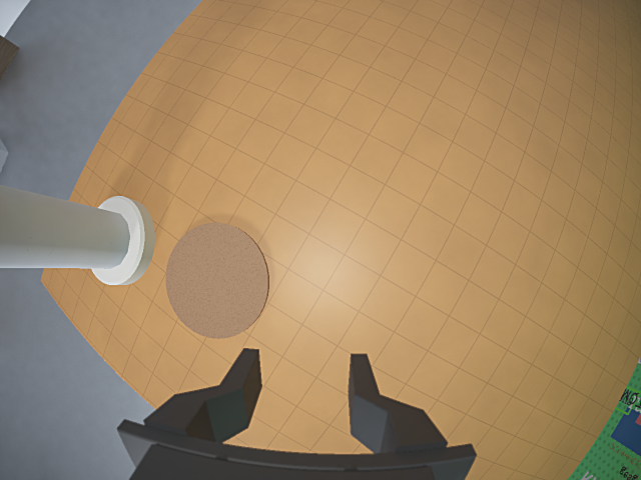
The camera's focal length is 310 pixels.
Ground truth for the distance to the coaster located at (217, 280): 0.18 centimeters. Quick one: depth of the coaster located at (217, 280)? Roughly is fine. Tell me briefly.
About 25 centimeters, going by the photo. Is 0.18 centimeters a typo?

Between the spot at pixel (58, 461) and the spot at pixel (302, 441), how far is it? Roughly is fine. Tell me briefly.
The distance is about 199 centimeters.

